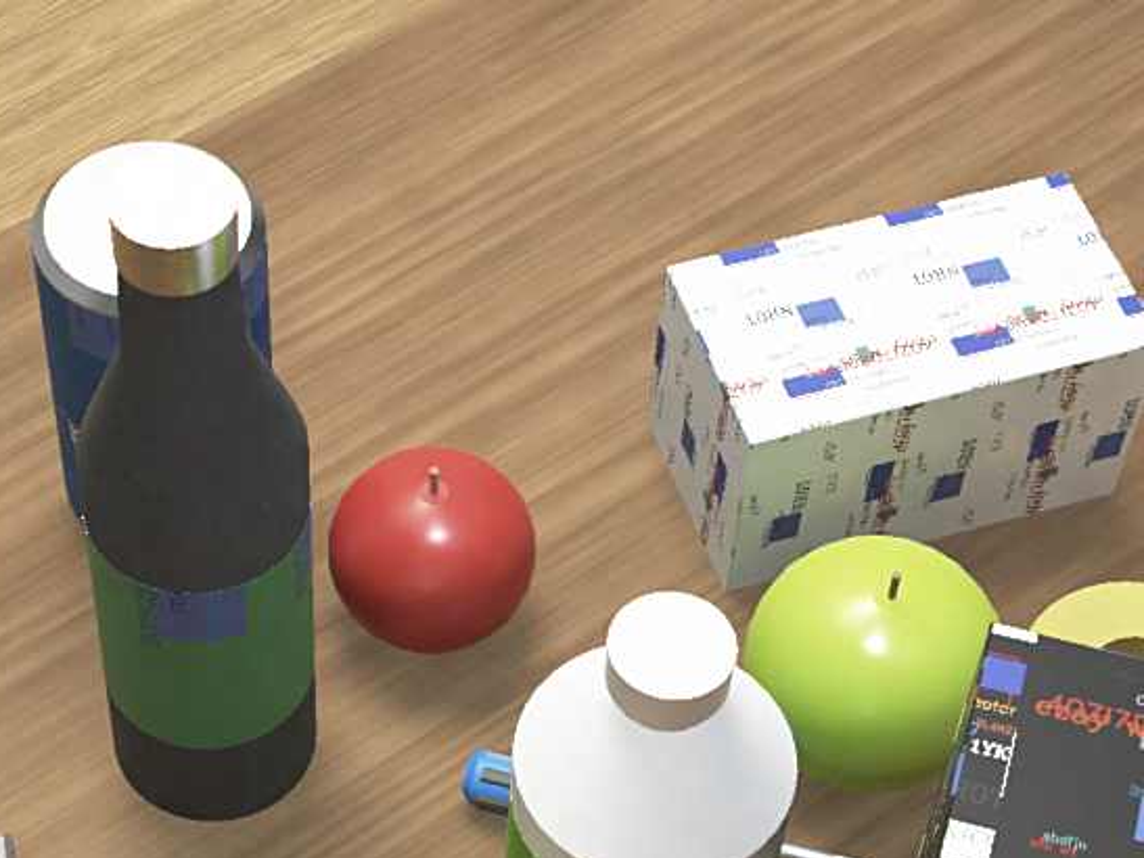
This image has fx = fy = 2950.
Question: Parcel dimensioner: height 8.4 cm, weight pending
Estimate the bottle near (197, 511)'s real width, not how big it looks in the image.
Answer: 5.8 cm

